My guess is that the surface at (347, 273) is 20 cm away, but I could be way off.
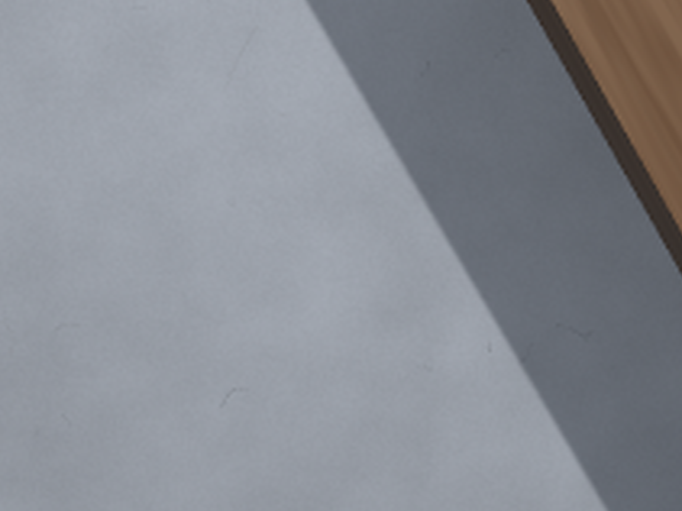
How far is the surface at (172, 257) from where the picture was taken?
20.7 cm
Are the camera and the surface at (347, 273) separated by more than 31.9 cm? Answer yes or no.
no
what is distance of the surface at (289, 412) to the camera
21.5 cm
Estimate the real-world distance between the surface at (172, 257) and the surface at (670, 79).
10.7 cm
